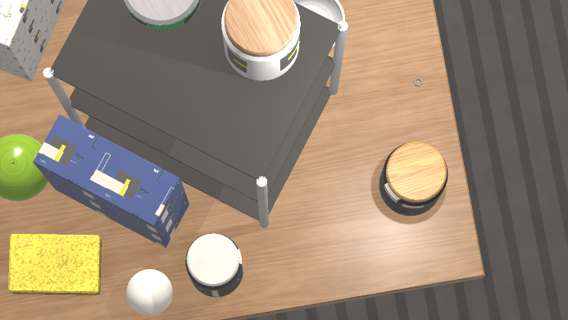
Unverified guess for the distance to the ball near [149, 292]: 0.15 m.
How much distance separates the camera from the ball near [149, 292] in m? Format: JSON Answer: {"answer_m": 2.27}
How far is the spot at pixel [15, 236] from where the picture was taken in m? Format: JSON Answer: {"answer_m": 2.31}
